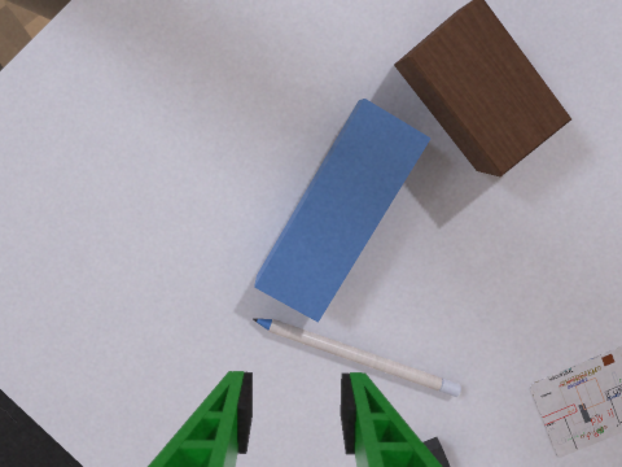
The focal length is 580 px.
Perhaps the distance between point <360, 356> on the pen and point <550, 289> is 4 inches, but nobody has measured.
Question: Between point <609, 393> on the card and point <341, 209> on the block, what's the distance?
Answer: around 8.2 inches

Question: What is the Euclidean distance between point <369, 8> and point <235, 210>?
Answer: around 5.2 inches

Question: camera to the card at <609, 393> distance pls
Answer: around 14.1 inches

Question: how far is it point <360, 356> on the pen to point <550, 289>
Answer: around 4.7 inches

